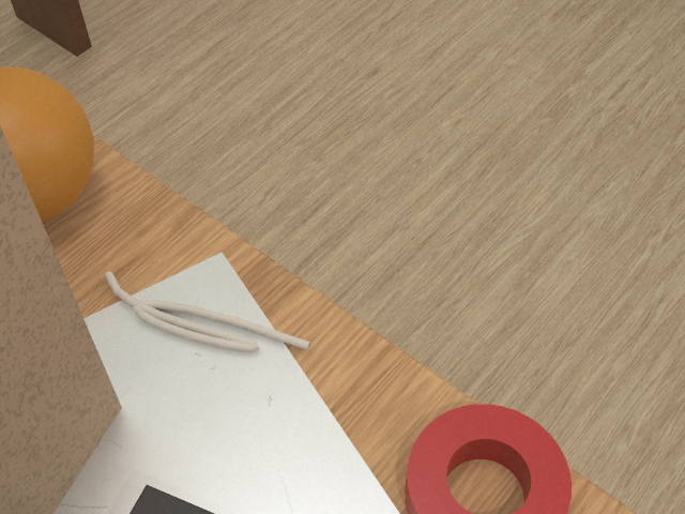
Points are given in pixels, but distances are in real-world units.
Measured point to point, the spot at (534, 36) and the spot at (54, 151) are 1566 millimetres apart.
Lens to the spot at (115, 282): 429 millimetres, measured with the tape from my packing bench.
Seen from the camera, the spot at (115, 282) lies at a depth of 429 millimetres.
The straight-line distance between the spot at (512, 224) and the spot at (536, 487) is 1238 millimetres.
